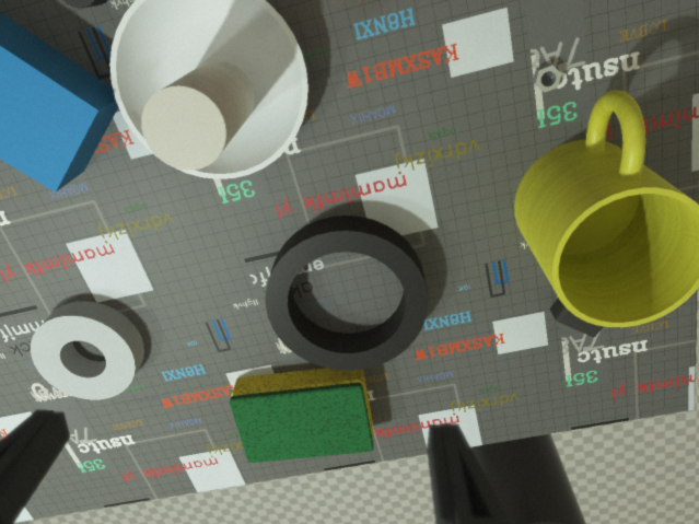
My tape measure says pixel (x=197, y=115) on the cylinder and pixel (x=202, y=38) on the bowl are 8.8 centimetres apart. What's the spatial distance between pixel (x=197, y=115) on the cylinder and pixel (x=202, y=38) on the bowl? 8.8 centimetres
